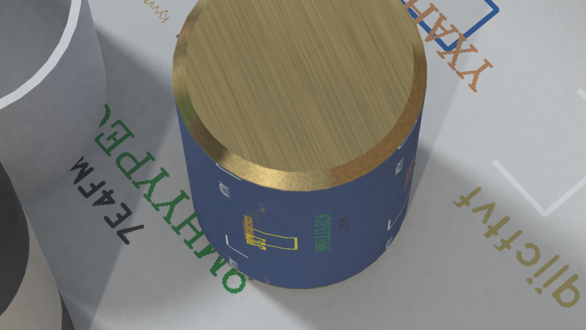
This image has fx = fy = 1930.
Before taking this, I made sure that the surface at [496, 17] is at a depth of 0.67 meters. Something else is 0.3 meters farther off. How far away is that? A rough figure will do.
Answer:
That would be 0.97 meters.
